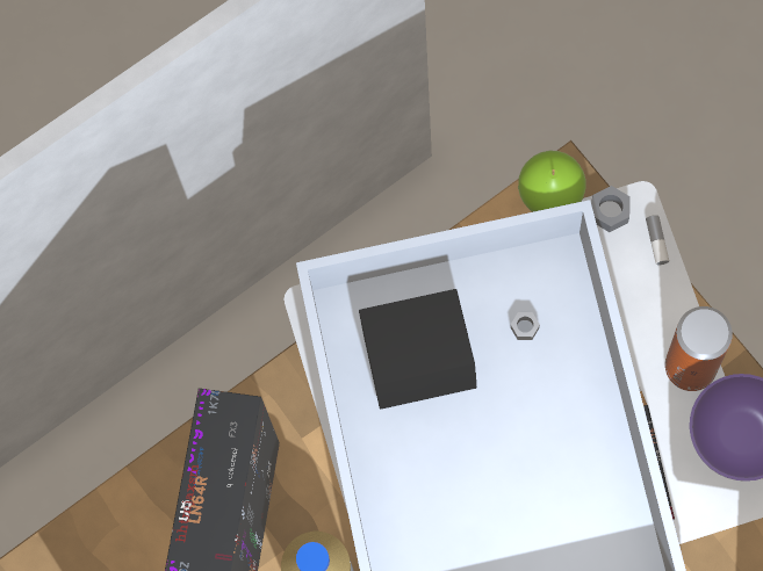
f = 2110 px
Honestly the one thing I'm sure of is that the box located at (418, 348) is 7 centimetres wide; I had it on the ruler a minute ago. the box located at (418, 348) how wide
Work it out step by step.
Physical size: about 7.0 cm (as stated)
There's nothing to calculate: the width is 7.0 cm.
